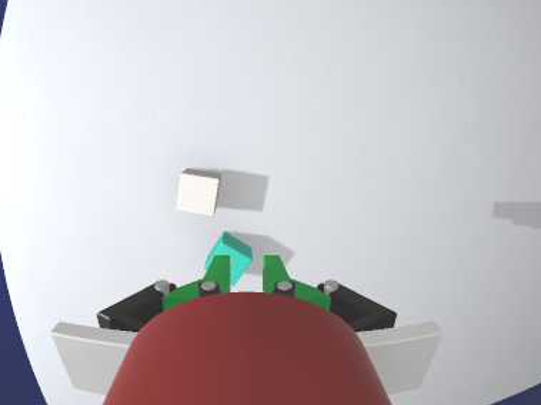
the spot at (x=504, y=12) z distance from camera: 27.4 centimeters.
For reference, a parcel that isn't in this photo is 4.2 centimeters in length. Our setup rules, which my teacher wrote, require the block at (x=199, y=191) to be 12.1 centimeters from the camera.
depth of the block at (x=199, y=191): 26.2 centimeters.
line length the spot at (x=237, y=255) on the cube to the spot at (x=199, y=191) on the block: 6.9 centimeters.
